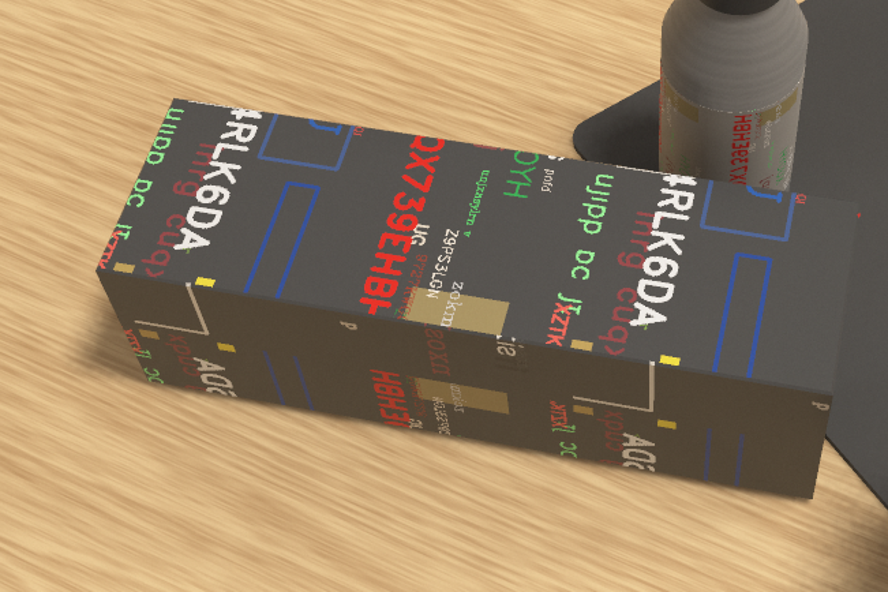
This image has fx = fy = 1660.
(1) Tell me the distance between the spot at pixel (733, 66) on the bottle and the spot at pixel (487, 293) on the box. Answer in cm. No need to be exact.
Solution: Approx. 10 cm
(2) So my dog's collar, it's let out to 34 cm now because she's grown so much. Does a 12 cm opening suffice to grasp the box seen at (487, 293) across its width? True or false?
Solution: True
